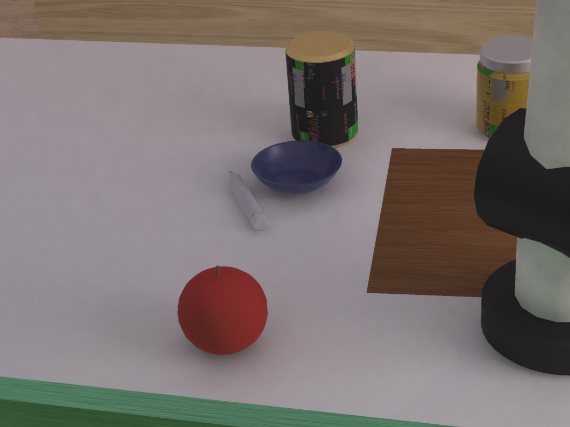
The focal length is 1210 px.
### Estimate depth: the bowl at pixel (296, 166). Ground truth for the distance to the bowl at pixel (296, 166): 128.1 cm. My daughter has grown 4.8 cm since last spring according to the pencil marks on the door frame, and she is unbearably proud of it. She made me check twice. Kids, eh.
128.1 cm

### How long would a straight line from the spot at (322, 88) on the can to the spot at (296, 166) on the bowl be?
8.7 cm

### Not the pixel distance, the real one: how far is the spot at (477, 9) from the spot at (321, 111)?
43.3 cm

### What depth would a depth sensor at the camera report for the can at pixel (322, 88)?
127.7 cm

